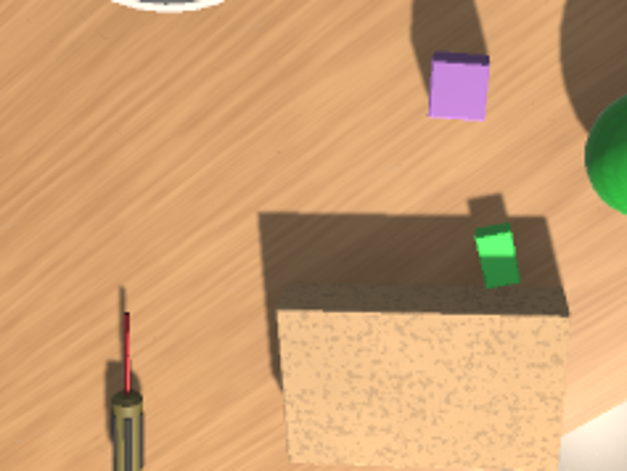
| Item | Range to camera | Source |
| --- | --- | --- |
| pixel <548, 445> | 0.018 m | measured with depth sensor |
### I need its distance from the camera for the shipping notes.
About 0.399 m, going by the photo. Is 0.018 m a typo?

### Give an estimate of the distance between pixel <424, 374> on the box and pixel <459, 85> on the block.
0.141 m

